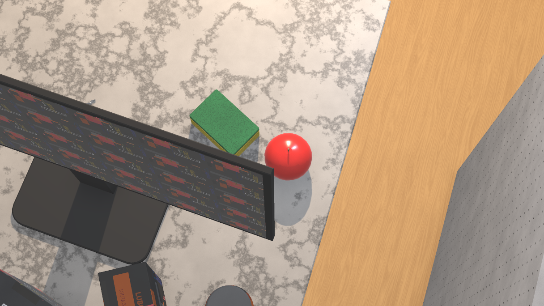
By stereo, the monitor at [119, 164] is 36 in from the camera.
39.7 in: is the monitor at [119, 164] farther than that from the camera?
no
